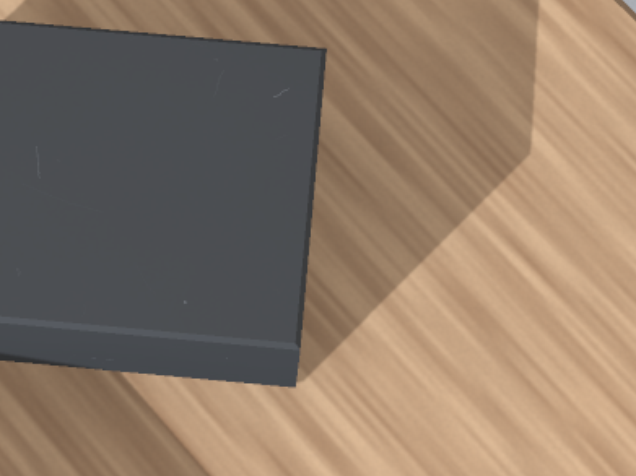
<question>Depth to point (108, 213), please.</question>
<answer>About 10 inches.</answer>
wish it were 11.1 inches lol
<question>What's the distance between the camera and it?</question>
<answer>Around 10 inches.</answer>
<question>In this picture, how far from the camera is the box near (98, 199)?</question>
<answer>10 inches.</answer>
